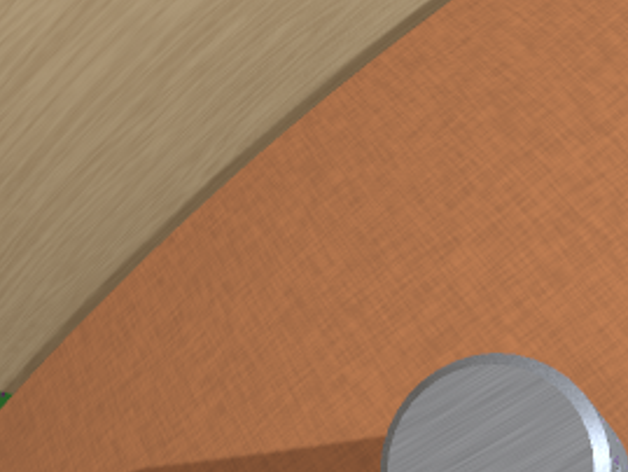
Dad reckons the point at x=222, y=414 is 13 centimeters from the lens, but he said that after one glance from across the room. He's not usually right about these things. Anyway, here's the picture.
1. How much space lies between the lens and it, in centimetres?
It's roughly 36.2 centimeters from the lens.
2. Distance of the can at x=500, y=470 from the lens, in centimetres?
Depth: 16.6 centimeters.
